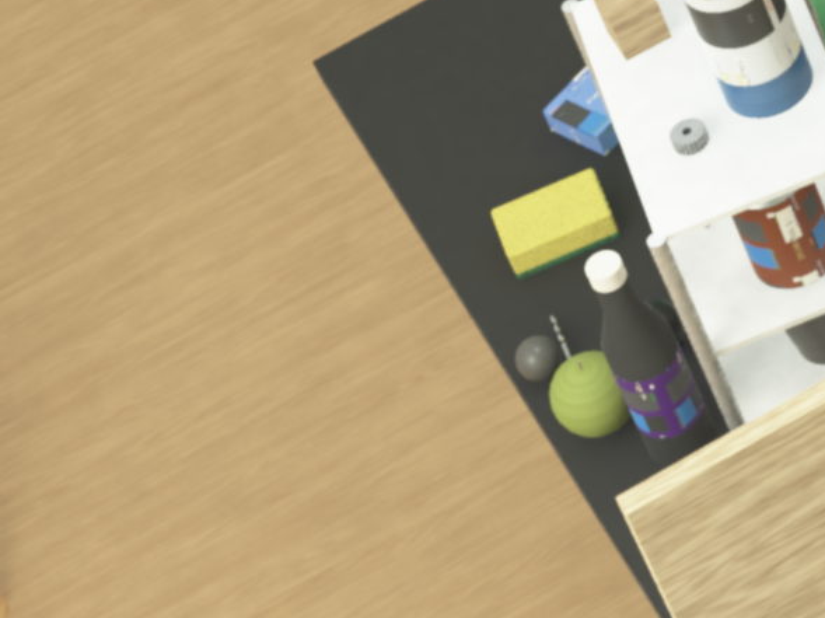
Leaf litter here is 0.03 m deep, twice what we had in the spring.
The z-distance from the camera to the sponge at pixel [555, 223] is 4.22 m.
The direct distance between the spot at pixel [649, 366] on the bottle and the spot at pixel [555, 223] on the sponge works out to 0.32 m.
